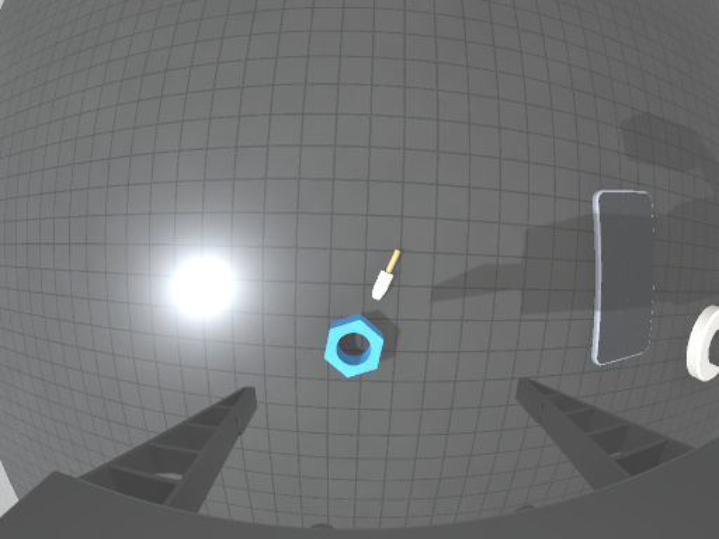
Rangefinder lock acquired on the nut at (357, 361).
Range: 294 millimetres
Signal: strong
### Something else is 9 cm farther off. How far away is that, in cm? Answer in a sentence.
That comes to 38.4 cm.

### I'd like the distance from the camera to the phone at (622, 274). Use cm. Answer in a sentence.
It's 29.3 cm away.

